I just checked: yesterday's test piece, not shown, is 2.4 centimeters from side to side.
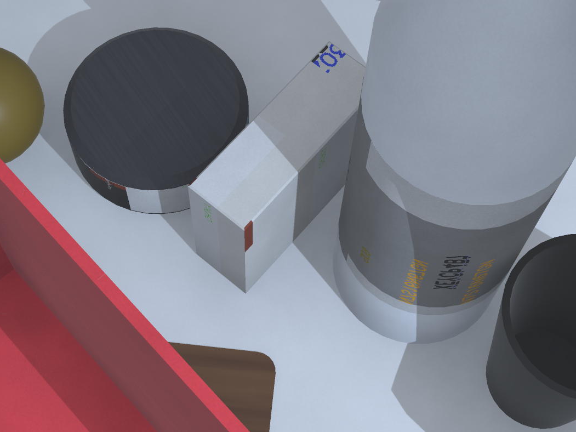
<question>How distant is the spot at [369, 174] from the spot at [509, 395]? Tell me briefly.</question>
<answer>I get 12.8 centimeters.</answer>
